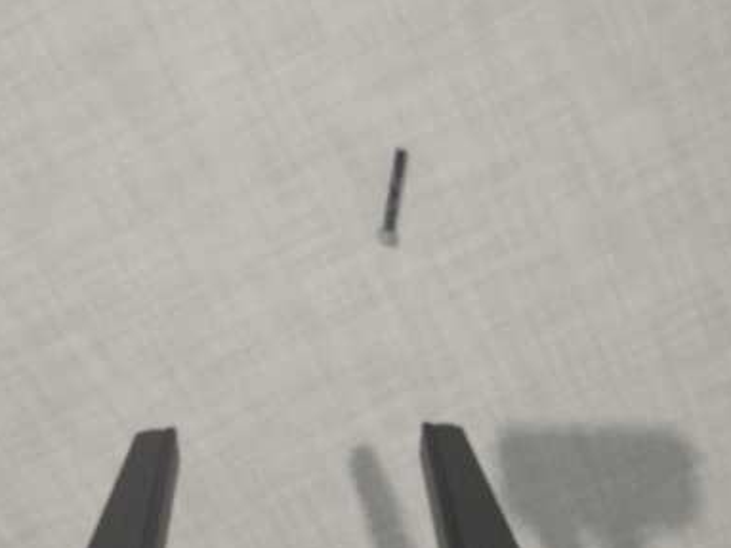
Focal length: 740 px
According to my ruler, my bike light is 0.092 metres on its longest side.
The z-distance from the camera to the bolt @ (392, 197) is 0.237 metres.
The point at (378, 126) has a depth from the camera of 0.234 metres.
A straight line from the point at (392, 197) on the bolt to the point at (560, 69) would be 0.067 metres long.
